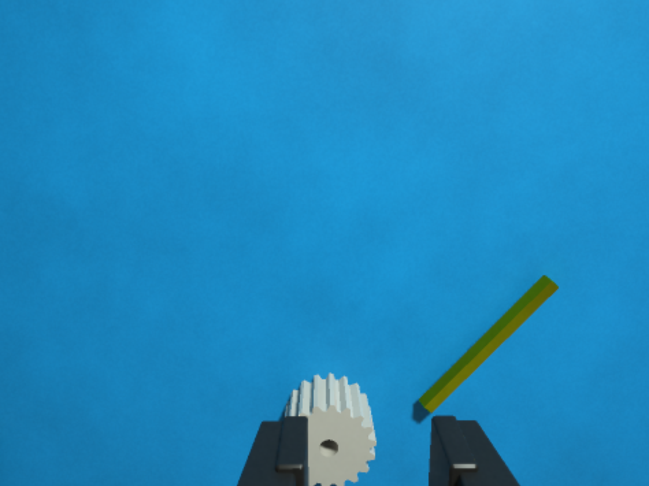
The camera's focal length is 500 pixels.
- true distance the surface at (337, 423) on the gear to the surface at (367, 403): 0.02 m
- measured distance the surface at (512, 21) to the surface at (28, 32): 0.151 m
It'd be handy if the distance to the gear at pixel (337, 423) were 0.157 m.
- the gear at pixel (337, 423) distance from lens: 0.161 m
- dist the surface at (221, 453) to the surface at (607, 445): 0.147 m
